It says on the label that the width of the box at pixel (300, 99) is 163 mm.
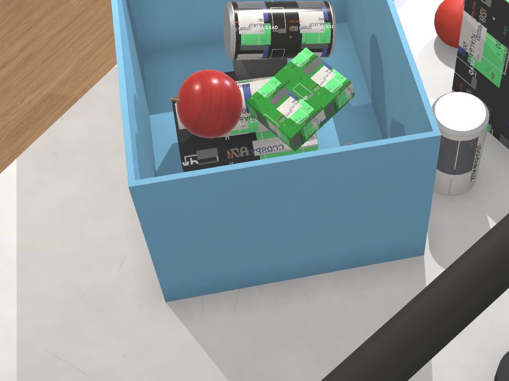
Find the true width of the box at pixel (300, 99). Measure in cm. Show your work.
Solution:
True span = 16.3 cm (your figure)
No estimate is needed, so the answer is 16.3 cm.
